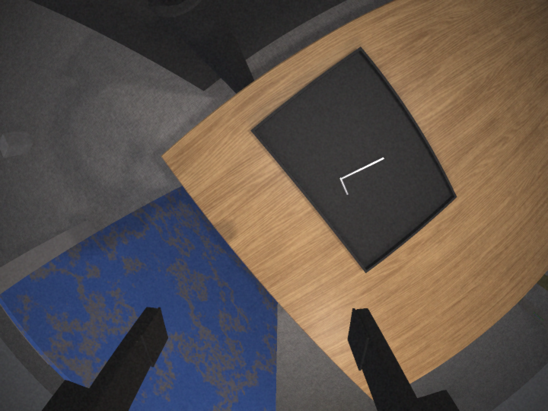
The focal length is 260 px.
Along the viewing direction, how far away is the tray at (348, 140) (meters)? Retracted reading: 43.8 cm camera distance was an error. Roughly 0.318 m
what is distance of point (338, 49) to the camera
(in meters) Roughly 0.292 m
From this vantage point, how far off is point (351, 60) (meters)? Roughly 0.292 m
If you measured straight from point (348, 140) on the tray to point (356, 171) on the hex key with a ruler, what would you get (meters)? Roughly 0.041 m
